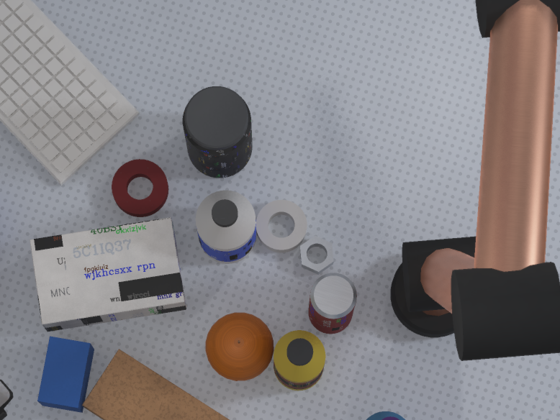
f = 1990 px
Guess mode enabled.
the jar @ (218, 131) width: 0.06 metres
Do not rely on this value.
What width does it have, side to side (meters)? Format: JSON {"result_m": 0.08}
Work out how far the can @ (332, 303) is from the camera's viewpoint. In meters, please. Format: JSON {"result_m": 2.25}
